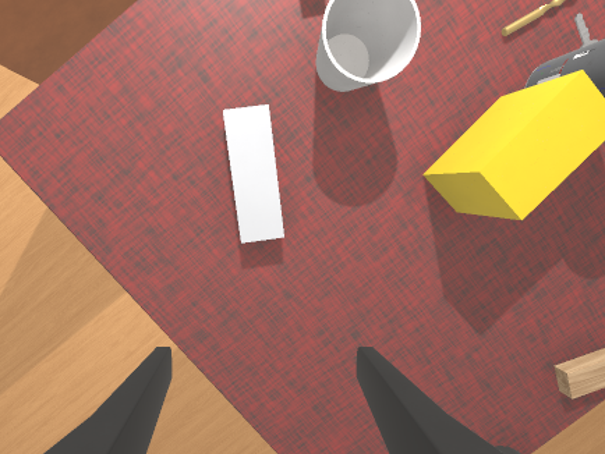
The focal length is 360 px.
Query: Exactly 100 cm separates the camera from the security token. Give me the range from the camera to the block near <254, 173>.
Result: 36 cm
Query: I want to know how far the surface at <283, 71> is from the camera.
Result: 38 cm
